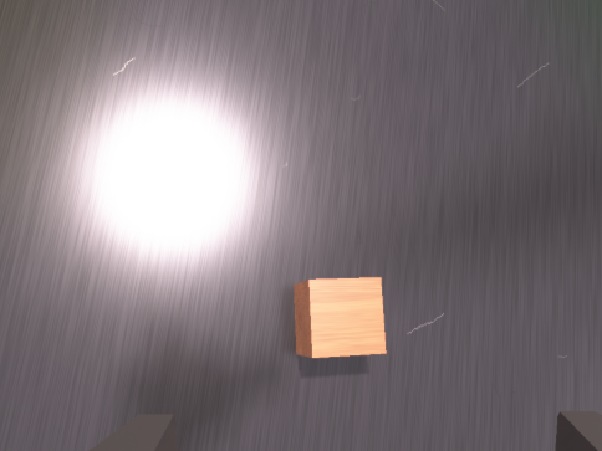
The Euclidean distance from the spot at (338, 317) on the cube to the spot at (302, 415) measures 5 centimeters.
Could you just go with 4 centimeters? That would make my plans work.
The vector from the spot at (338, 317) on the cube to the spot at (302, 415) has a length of 5 centimeters.
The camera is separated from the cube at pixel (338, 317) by 25 centimeters.
